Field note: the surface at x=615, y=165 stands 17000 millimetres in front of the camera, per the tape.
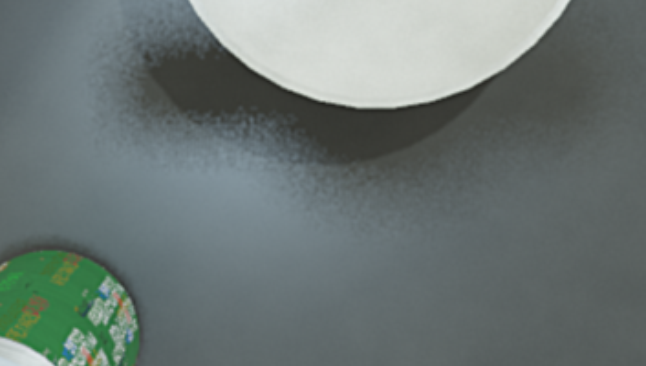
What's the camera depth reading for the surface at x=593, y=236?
457 millimetres.
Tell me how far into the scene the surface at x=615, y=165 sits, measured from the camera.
I think there's been a mix-up: it looks like 453 millimetres, not 17000 millimetres.
